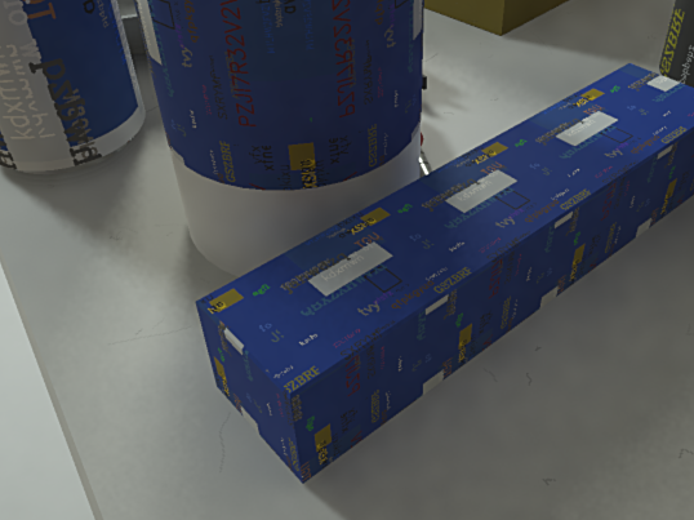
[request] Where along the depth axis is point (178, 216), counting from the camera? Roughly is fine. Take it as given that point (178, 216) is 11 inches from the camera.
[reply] 11 inches
